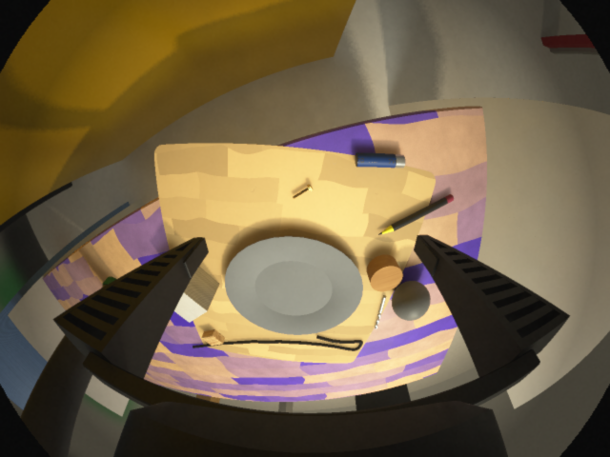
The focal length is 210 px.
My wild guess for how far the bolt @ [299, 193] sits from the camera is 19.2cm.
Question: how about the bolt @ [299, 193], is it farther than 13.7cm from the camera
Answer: Yes.

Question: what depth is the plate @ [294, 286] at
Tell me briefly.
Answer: Around 27.8cm.

